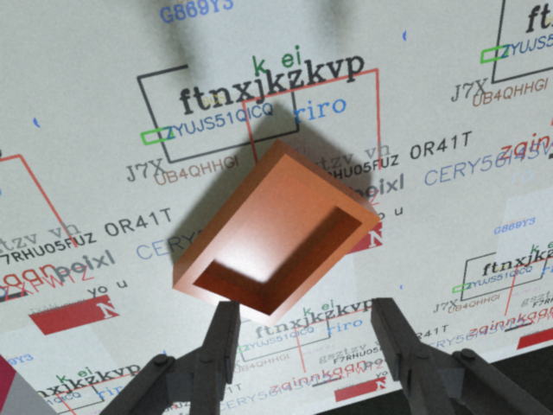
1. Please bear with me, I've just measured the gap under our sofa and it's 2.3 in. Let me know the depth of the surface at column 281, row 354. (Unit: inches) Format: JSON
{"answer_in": 12.1}
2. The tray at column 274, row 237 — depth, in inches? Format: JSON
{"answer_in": 9.4}
